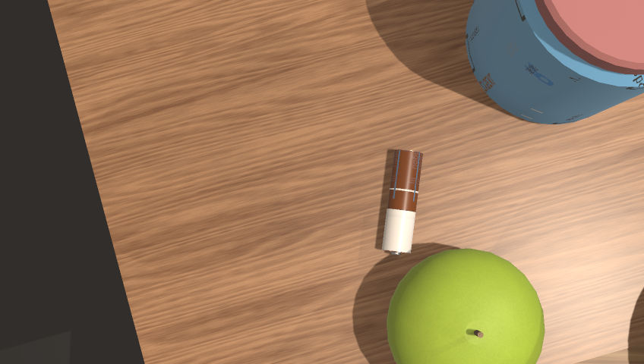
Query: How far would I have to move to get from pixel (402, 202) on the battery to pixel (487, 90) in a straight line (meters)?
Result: 0.07 meters.
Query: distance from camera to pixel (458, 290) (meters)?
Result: 0.452 meters.
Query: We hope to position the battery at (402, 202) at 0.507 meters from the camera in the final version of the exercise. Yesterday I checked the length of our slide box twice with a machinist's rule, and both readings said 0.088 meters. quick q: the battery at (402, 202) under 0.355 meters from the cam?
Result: No.
